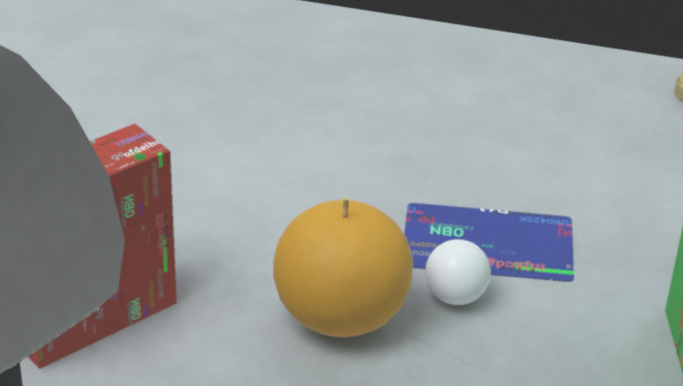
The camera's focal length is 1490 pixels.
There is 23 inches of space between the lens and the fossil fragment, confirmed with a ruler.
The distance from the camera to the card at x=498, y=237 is 29.9 inches.
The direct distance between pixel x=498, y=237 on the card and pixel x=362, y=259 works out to 4.9 inches.
